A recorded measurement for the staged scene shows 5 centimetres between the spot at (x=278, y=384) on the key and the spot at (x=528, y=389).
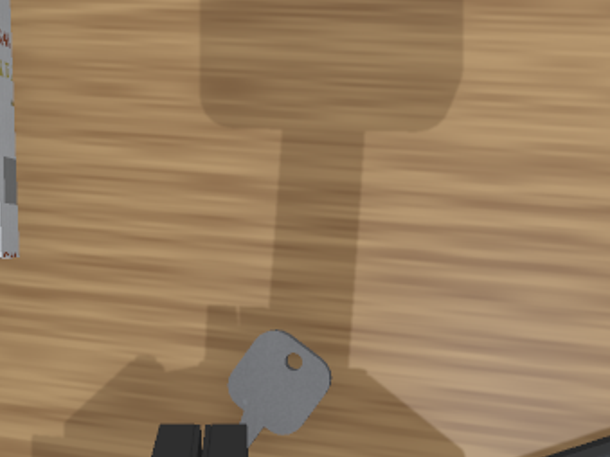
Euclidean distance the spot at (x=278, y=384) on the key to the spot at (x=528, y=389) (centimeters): 5
